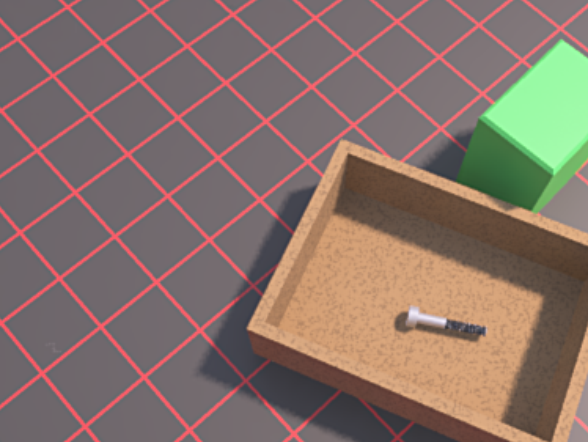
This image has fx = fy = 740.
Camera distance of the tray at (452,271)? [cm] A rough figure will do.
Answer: 27 cm.
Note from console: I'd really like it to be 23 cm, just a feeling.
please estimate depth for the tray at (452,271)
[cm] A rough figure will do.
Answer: 27 cm.
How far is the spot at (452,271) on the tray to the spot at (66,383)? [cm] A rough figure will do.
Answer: 15 cm.
